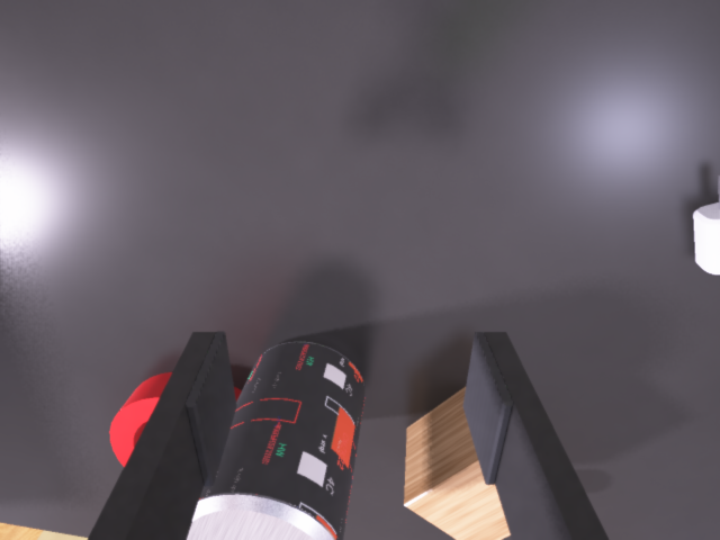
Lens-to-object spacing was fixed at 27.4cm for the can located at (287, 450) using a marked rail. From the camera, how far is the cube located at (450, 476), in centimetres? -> It's 31.8cm away.
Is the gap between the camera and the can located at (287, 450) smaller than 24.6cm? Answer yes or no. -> no
